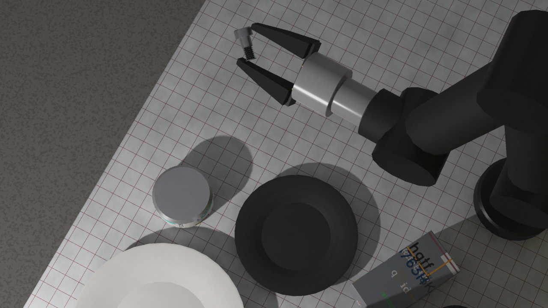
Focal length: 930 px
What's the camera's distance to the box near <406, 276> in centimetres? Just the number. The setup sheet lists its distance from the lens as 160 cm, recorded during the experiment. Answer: 160
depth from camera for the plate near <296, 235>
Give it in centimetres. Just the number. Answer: 169
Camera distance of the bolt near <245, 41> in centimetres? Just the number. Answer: 161.8
